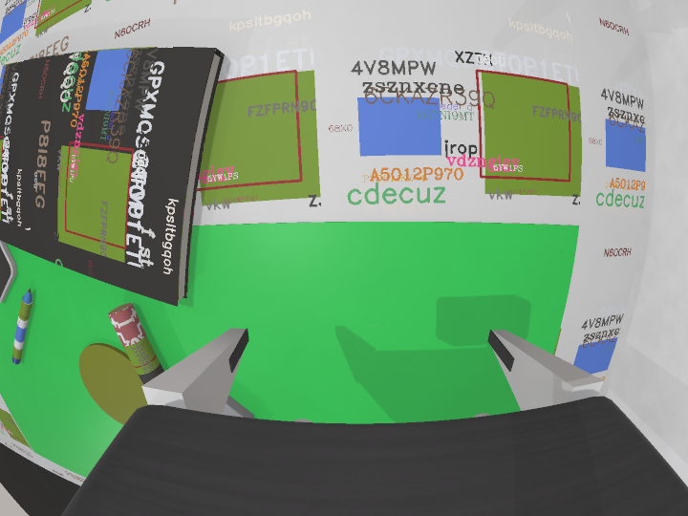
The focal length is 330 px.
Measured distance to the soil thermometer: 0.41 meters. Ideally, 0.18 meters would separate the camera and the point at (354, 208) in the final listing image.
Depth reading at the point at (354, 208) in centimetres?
Close to 19 centimeters.
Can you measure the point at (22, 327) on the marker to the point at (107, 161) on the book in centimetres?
Around 22.2 centimeters, point to point.
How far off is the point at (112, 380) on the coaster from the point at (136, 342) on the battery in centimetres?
That's roughly 8 centimeters.
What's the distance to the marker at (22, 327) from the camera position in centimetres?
Looks like 21.8 centimeters.
